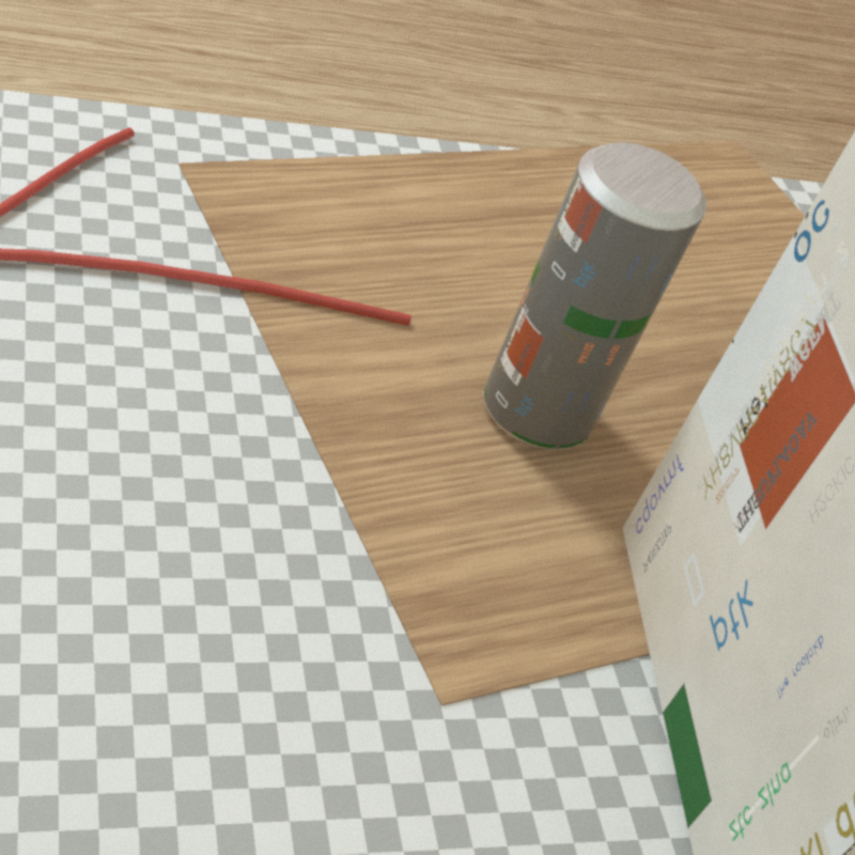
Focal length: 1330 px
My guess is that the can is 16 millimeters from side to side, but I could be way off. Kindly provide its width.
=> roughly 52 millimeters
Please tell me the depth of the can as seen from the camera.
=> roughly 530 millimeters
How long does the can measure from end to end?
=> roughly 138 millimeters
